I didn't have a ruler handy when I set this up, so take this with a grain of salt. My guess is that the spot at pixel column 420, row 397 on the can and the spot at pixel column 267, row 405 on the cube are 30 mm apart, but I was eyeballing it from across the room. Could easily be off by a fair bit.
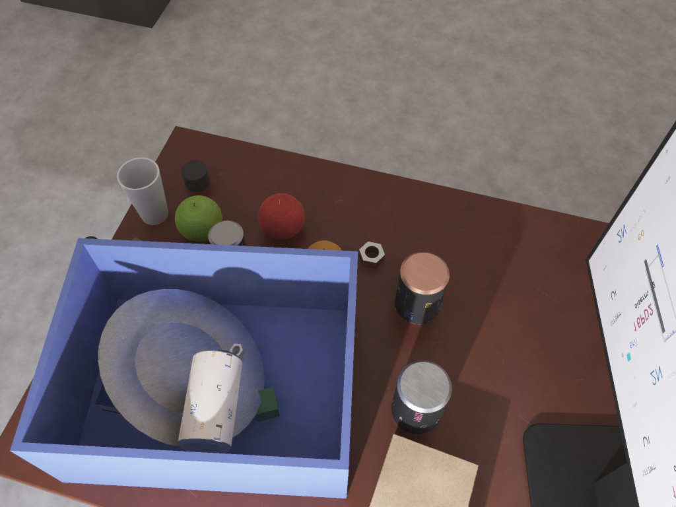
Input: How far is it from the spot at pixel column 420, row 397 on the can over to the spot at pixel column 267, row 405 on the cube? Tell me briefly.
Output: Roughly 224 mm in a straight line.
